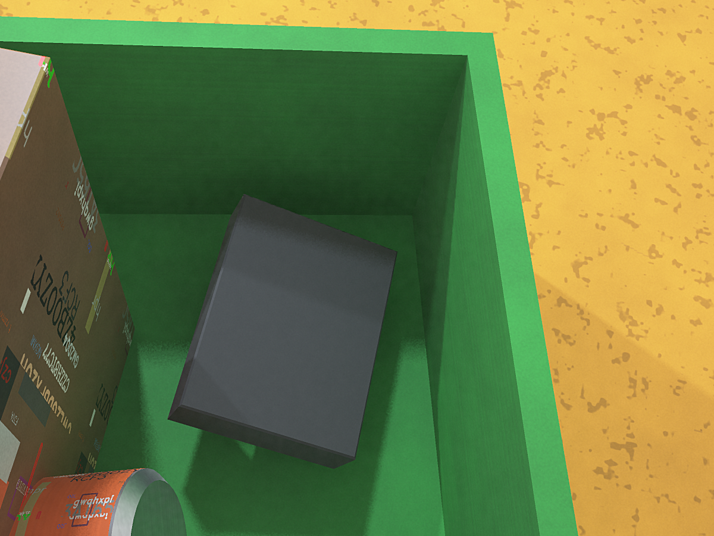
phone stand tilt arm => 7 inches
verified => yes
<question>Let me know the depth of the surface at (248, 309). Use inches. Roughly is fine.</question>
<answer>13 inches</answer>
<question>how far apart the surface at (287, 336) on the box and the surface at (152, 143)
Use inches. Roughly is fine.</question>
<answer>4 inches</answer>
